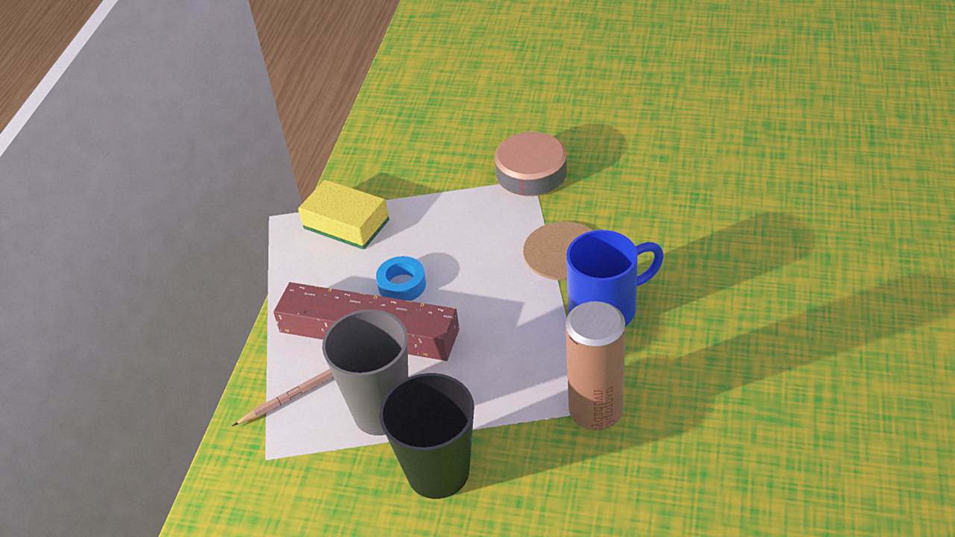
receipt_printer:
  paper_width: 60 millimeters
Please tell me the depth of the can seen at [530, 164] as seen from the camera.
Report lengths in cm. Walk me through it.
Physical size ≈ 8.3 cm
Edge pixels: (495, 164), (566, 164)
Apparent size = 566 − 495 = 71 px
Focal length ≈ 1120 px
Distance = focal length × physical size ÷ apparent size = 1120 × 8.3 ÷ 71 = 130.9 cm
